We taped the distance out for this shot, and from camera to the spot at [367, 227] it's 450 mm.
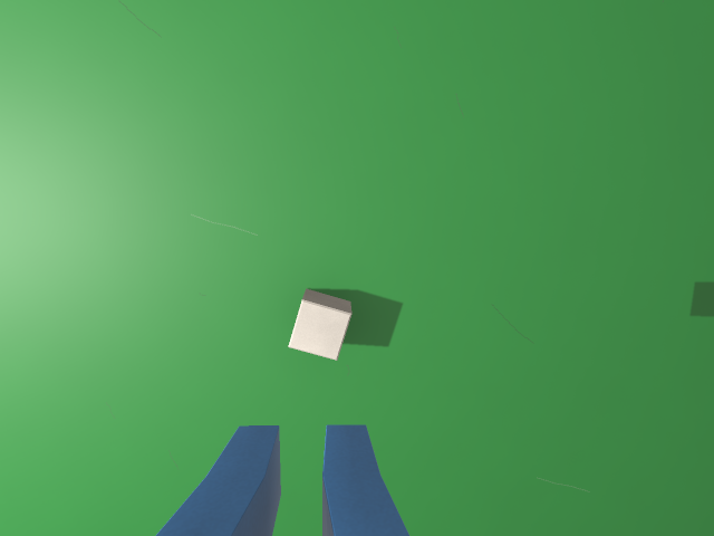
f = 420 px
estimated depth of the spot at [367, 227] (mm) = 450
